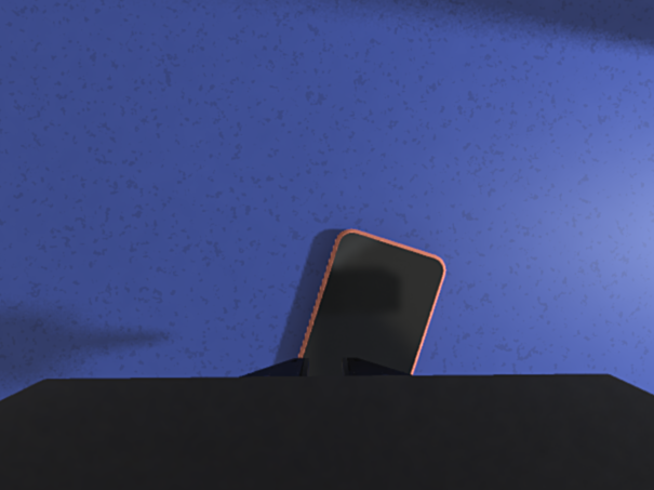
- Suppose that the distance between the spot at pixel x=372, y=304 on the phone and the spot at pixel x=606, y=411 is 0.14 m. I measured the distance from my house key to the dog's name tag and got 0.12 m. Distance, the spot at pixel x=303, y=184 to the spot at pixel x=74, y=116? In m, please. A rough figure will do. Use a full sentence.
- The segment joining the spot at pixel x=303, y=184 and the spot at pixel x=74, y=116 has a length of 0.17 m.
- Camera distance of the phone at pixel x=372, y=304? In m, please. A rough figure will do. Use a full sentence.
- The distance from the camera to the phone at pixel x=372, y=304 is 0.21 m.
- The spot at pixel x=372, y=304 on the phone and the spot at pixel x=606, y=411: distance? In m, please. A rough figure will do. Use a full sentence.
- Going straight from the spot at pixel x=372, y=304 on the phone to the spot at pixel x=606, y=411 covers 0.14 m.
